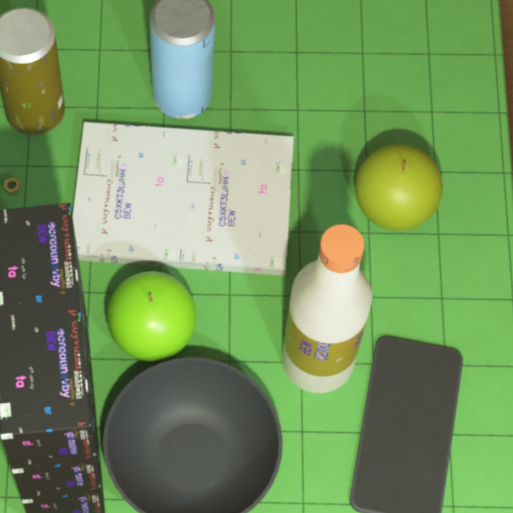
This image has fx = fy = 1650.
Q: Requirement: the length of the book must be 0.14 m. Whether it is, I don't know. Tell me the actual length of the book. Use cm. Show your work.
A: Distance from the camera ≈ 141.0 cm
Edge pixels: (76, 191), (289, 206)
Size in pixels = √((289 − 76)² + (206 − 191)²) = 214 px
Actual size = distance from the camera × size in pixels ÷ focal length = 141.0 × 214 ÷ 1650 = 18.3 cm
